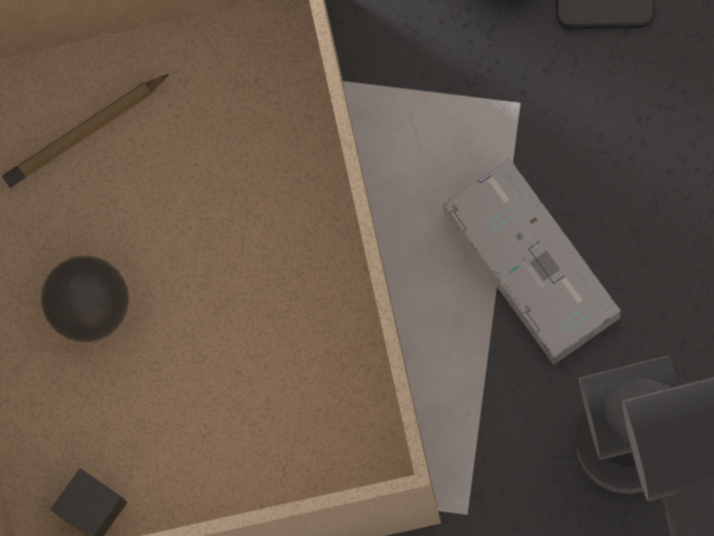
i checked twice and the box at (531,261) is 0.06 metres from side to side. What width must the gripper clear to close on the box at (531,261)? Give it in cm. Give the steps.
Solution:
Physical size ≈ 6.0 cm (as stated)
There's nothing to calculate: the width is 6.0 cm.
